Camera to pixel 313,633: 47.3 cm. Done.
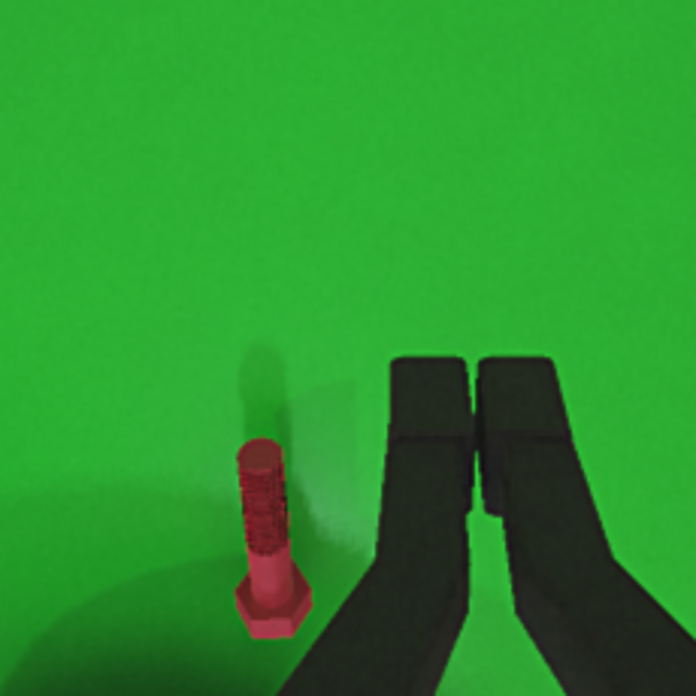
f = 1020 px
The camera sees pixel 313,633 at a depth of 47.3 cm.
